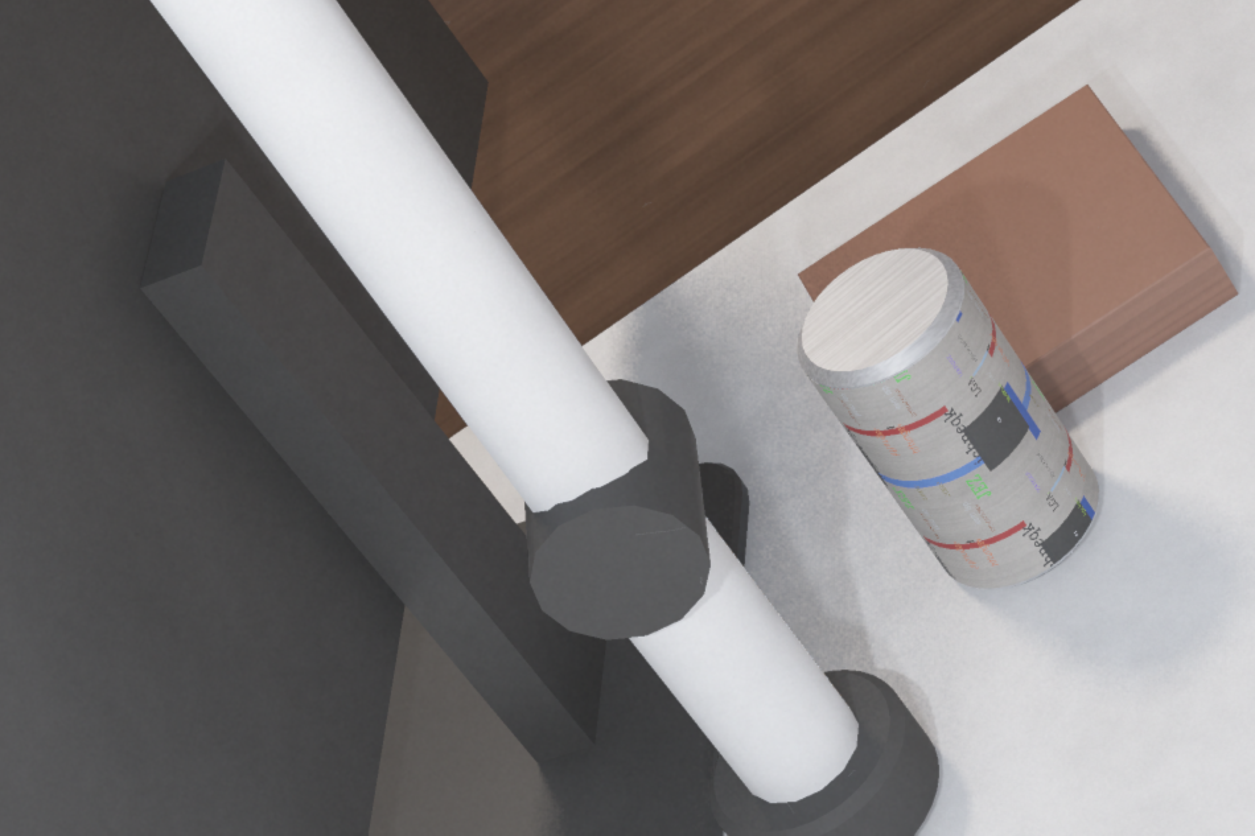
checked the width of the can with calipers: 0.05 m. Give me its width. That's given as 0.05 m.
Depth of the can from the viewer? That's 1.12 m.
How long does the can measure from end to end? 0.1 m.
